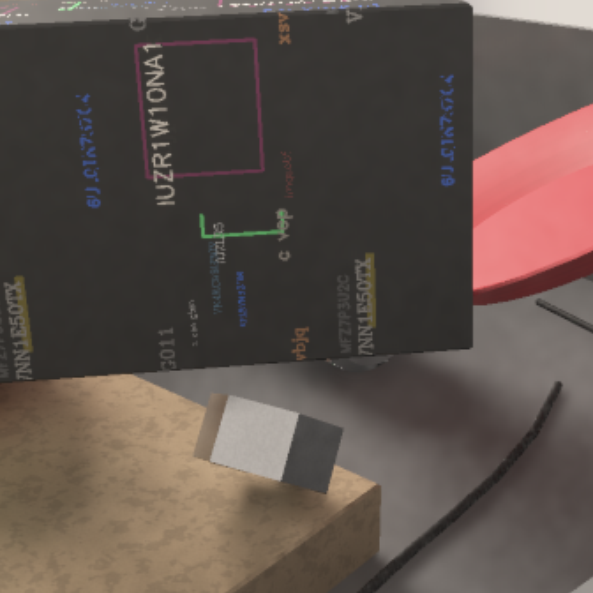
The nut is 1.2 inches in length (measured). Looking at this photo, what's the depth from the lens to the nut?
8.6 inches
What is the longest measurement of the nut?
1.2 inches
